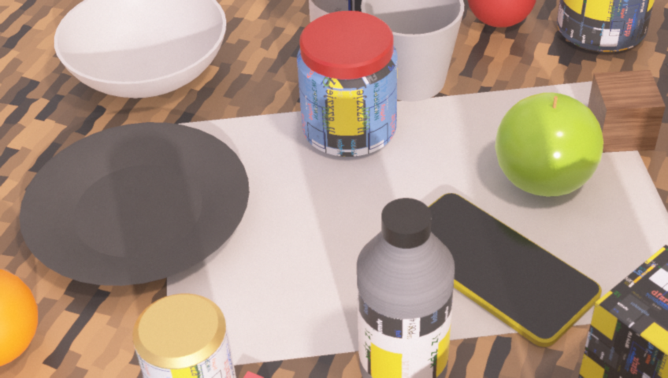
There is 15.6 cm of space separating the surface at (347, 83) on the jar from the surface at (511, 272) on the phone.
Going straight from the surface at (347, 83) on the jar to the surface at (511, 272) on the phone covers 15.6 cm.
